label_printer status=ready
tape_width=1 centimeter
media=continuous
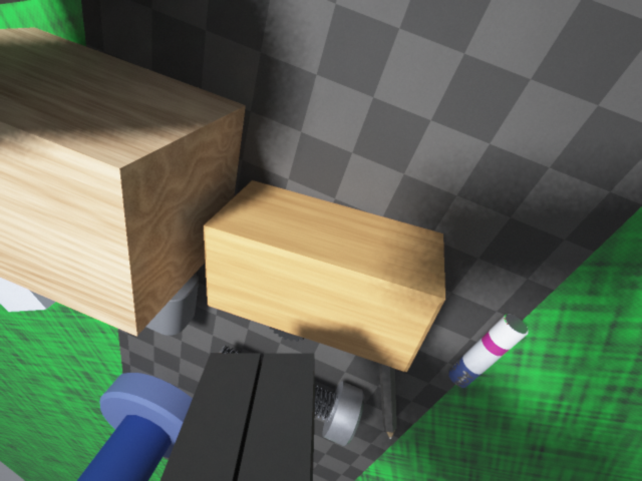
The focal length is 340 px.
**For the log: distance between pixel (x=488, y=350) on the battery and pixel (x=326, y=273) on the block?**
8.8 centimeters.

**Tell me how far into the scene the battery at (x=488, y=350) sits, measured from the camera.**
14.7 centimeters.

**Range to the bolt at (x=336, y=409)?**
18.1 centimeters.

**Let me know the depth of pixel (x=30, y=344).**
29.6 centimeters.

